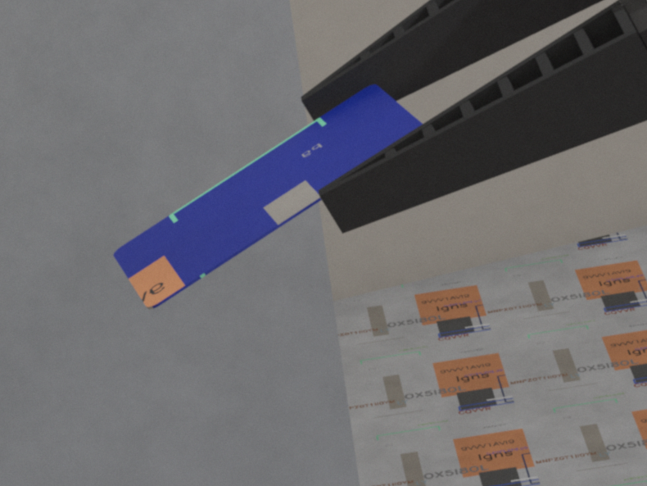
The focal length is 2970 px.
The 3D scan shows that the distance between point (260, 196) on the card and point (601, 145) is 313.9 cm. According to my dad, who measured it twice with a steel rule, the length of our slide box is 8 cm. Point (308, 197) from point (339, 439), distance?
Straight line: 165.9 cm.
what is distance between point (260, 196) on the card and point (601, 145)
313.9 cm
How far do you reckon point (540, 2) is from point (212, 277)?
154.6 cm
